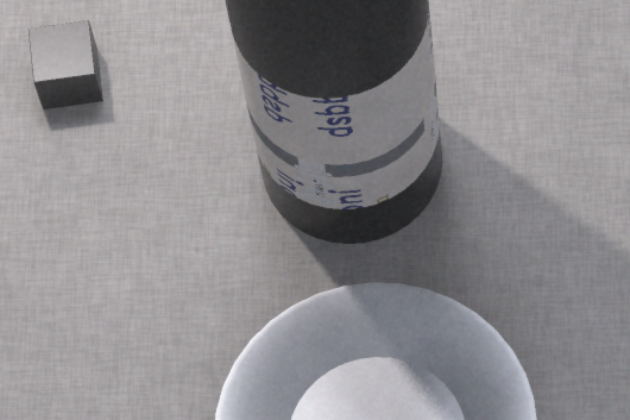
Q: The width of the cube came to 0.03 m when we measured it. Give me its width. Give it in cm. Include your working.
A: Physical span ~ 3.0 cm (as stated)
No estimate is needed, so the answer is 3.0 cm.
